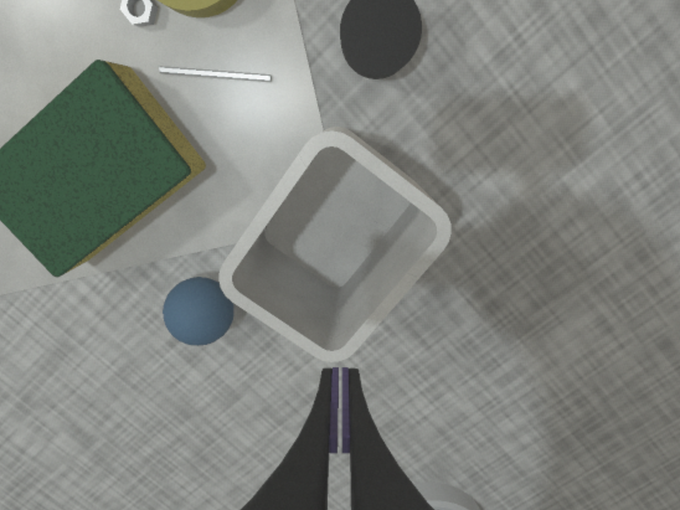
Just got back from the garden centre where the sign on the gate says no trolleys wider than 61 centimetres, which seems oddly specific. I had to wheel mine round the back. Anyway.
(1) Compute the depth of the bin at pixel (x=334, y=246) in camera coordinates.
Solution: roughly 29 centimetres
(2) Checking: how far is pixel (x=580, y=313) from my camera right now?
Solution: roughly 30.5 centimetres
